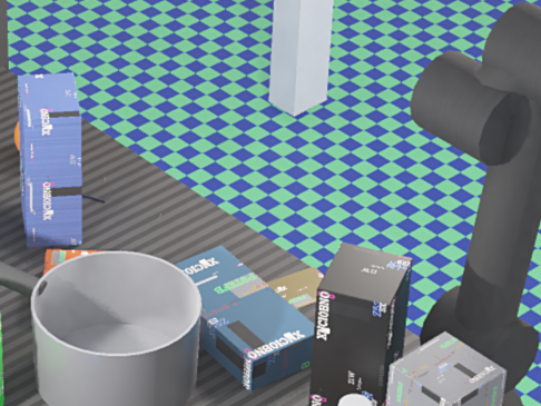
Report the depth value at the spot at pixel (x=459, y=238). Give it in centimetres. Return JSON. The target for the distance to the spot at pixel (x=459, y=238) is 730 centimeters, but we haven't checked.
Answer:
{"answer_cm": 357}
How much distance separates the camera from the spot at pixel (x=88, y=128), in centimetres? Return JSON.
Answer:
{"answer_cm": 267}
